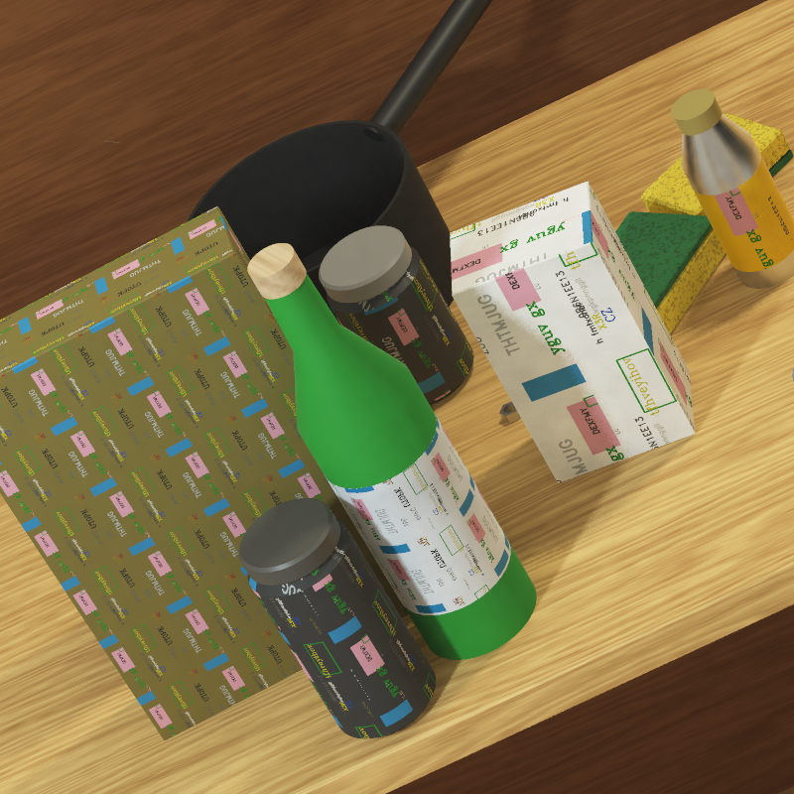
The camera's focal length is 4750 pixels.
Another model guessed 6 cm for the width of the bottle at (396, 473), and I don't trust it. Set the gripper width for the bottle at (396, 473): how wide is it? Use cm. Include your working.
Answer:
Depth ~ 284.0 cm
Edges: (328, 479), (435, 415)
Size in pixels = sqrt((435 - 328)**2 + (479 - 415)**2) = 125 px
True size = depth * size in pixels / focal length = 284.0 * 125 / 4750 = 7.5 cm
